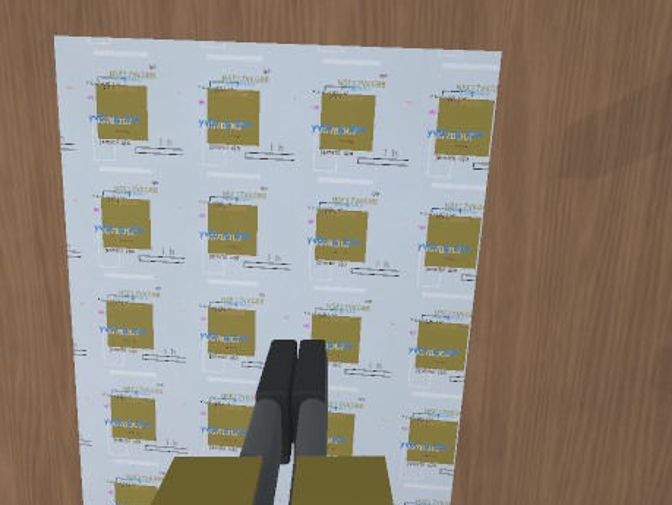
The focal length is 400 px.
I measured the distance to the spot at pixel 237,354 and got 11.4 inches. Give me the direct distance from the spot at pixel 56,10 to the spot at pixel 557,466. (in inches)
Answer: 18.1 inches
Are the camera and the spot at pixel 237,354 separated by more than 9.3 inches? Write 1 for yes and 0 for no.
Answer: 1
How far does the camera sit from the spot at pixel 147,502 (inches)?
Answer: 12.6 inches
